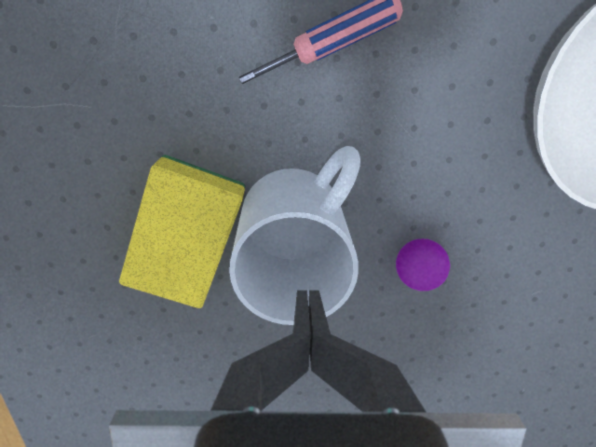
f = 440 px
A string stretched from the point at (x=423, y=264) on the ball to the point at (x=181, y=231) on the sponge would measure 17.3 centimetres.
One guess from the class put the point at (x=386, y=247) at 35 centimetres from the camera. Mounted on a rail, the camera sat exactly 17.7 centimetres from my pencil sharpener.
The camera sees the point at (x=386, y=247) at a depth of 35.3 centimetres.
